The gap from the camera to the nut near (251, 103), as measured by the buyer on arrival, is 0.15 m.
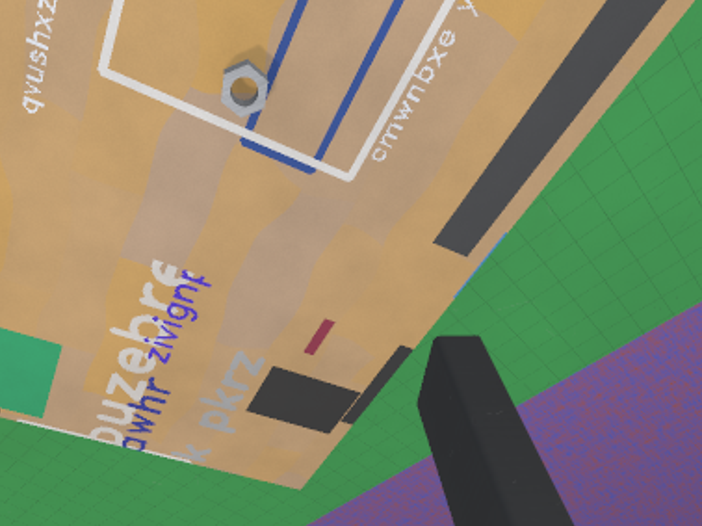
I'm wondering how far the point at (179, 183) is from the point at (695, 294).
approx. 0.194 m
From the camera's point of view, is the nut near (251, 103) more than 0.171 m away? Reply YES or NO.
NO
